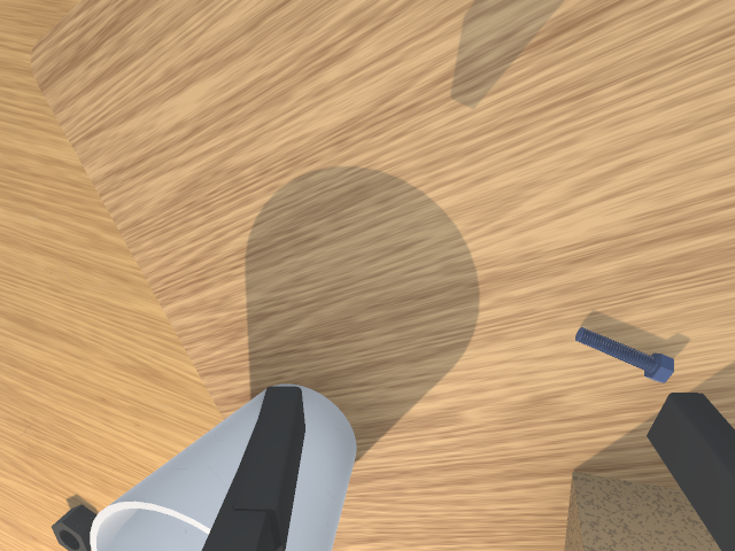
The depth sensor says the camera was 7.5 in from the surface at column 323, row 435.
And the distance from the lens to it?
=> 7.5 in
